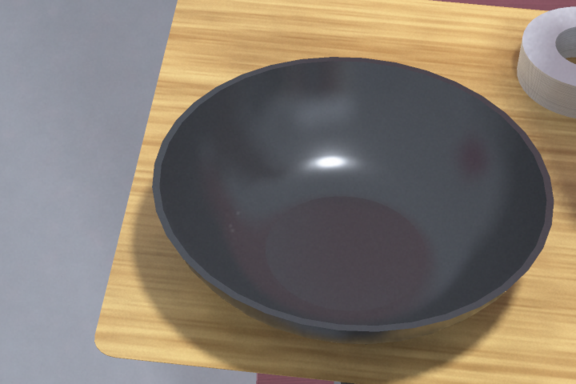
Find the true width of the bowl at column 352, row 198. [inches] About 6.4 inches.
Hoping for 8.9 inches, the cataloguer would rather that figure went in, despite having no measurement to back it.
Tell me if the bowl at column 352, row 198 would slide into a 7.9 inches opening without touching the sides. Yes.
